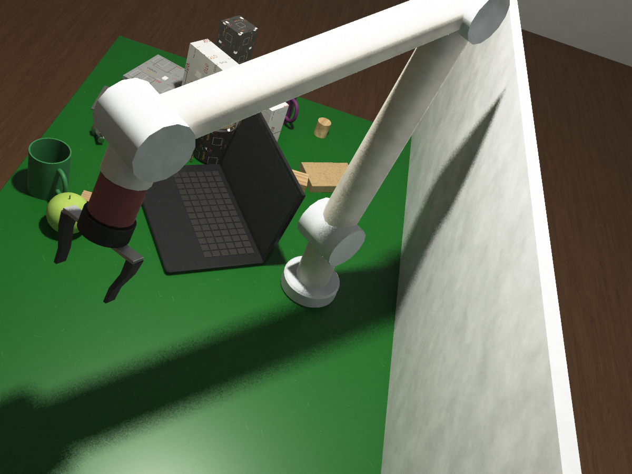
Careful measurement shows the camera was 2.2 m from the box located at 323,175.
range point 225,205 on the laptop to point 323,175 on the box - 0.34 m.
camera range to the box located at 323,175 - 2.2 m.
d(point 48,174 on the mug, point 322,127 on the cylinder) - 0.89 m.
